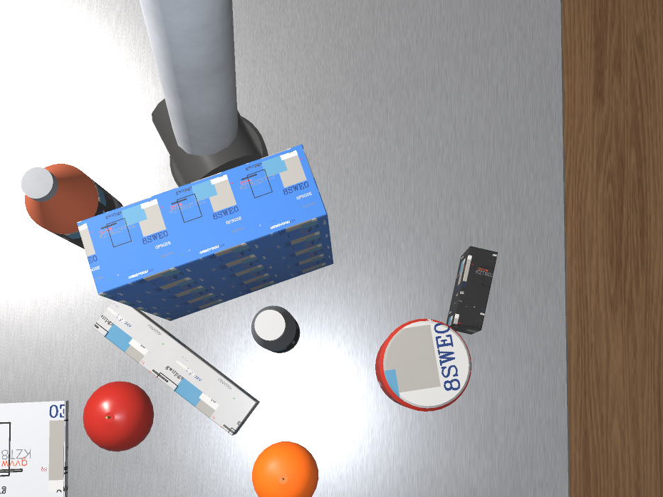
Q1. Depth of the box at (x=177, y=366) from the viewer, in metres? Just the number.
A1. 0.855

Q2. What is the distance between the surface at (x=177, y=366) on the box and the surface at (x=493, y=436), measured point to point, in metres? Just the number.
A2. 0.349

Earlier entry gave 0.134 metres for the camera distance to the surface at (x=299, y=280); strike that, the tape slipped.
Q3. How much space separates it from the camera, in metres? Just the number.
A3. 0.904

